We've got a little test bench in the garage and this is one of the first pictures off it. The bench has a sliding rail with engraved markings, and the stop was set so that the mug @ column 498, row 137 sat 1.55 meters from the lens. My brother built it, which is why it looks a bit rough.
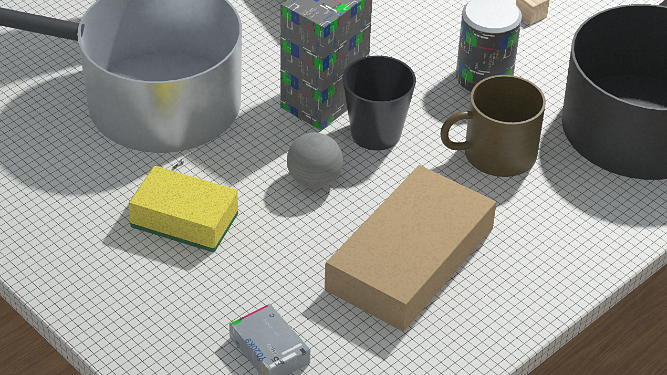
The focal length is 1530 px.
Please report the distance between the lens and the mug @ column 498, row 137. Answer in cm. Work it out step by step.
Distance from the camera = 155.0 cm, as given
No estimate is needed, so the answer is 155.0 cm.
